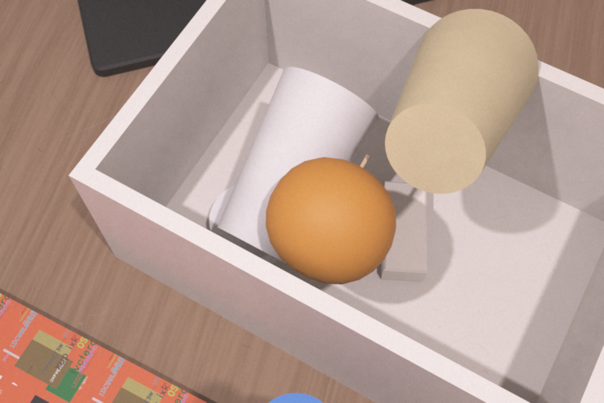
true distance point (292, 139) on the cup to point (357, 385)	15.7 centimetres.
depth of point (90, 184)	43 centimetres.
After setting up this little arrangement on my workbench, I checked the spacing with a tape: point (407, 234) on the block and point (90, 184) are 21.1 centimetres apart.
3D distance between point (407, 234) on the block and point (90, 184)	21.1 centimetres.
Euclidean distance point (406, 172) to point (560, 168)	16.7 centimetres.
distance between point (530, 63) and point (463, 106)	8.7 centimetres.
